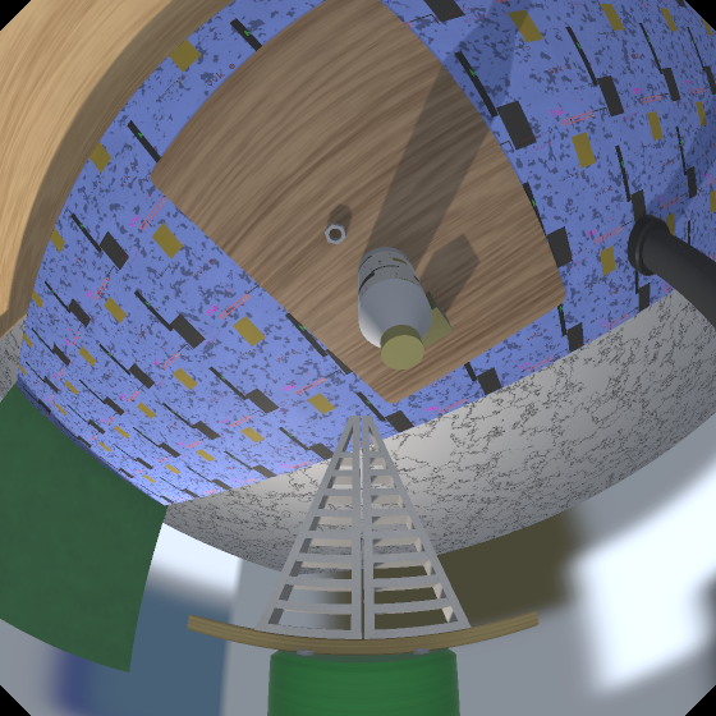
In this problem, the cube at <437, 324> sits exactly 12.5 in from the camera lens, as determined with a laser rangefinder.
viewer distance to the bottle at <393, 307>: 8.5 in
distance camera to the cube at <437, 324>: 12.5 in
